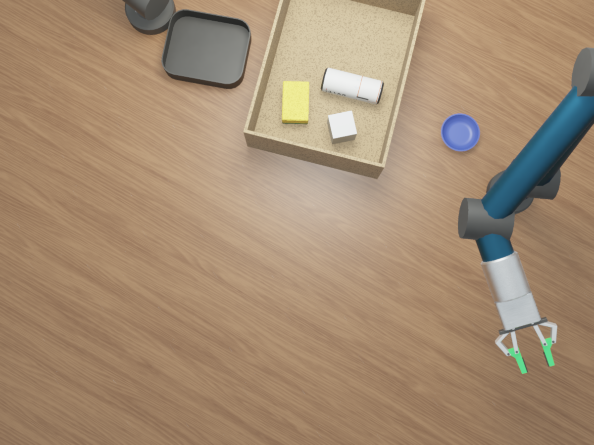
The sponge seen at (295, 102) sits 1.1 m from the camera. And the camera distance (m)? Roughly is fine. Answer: 1.1 m.
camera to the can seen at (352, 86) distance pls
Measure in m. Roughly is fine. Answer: 1.1 m.
